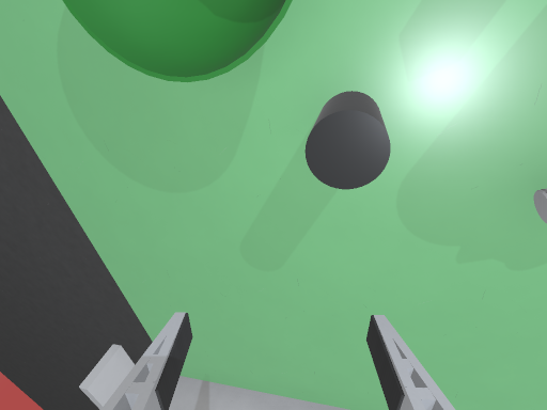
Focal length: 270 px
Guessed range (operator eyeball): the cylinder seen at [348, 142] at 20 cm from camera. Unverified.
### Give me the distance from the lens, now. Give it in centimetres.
15.3 cm.

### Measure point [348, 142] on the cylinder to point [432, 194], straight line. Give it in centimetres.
11.5 cm.

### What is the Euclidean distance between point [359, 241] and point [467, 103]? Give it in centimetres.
14.1 cm.

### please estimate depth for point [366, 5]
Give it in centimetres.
17.2 cm.

